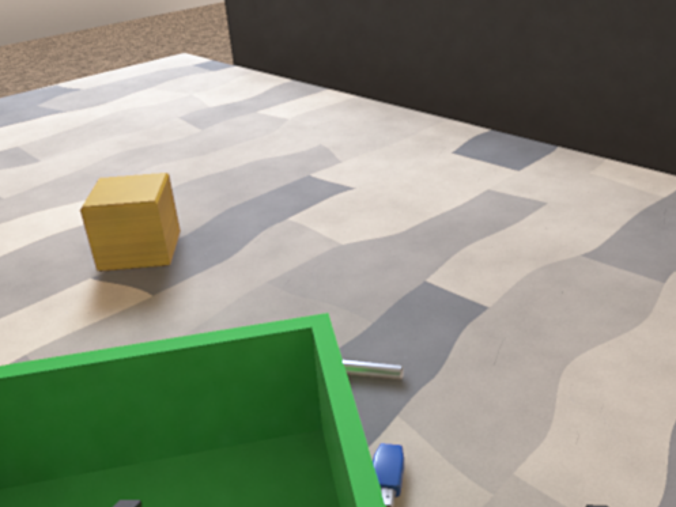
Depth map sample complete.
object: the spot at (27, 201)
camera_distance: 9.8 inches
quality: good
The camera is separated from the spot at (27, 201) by 9.8 inches.
